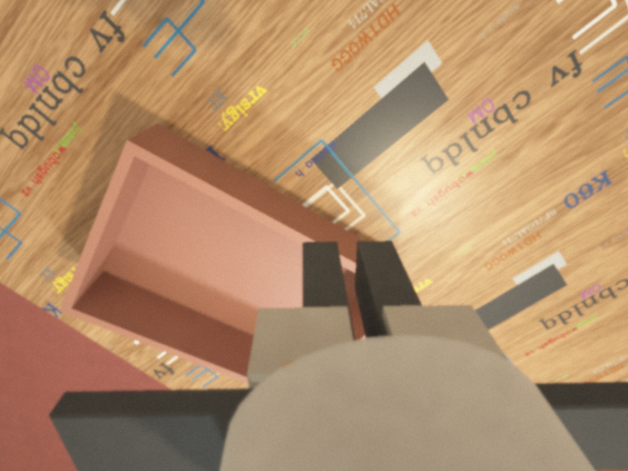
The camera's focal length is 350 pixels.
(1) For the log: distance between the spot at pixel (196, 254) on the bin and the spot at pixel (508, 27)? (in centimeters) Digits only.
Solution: 31.4
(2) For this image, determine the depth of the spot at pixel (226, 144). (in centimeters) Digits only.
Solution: 28.9
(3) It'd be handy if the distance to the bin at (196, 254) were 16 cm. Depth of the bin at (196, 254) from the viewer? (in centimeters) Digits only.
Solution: 33.4
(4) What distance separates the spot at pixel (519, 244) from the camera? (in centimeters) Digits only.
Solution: 34.7
